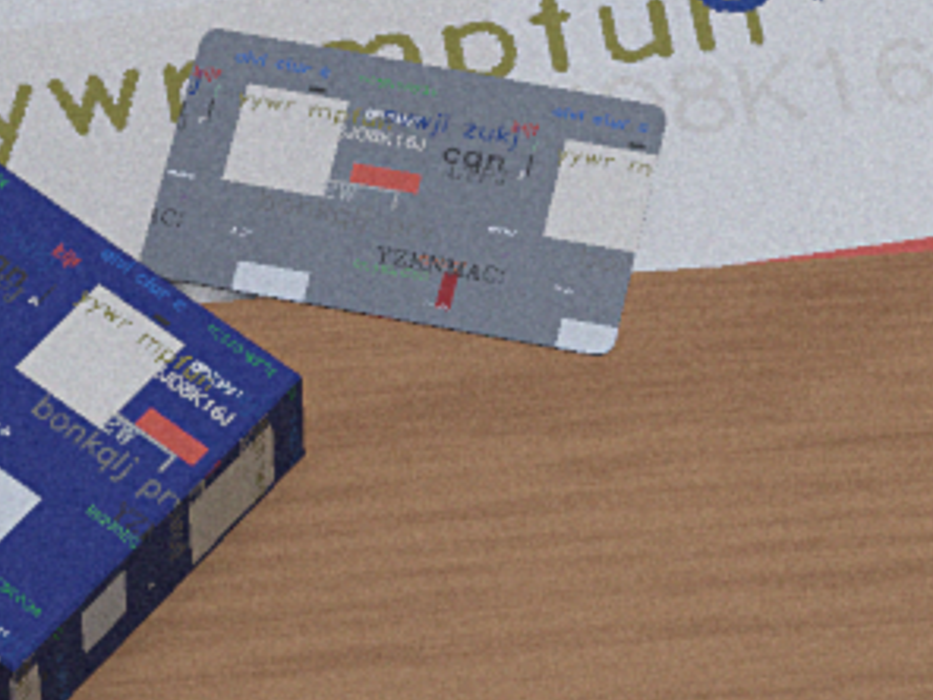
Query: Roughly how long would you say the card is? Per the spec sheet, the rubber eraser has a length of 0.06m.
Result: 0.09m
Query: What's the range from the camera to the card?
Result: 1.31m
